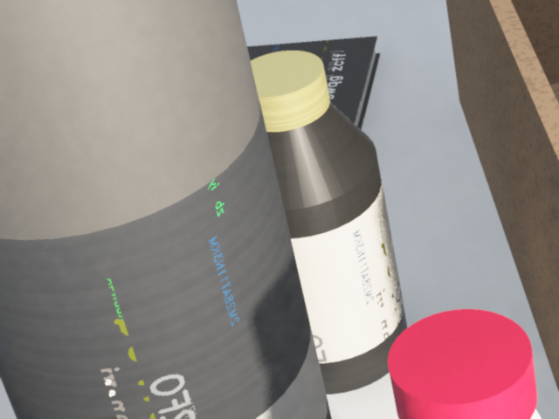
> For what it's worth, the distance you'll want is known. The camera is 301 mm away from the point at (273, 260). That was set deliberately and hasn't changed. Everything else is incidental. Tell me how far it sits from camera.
301 mm
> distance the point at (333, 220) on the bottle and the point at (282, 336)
76 mm
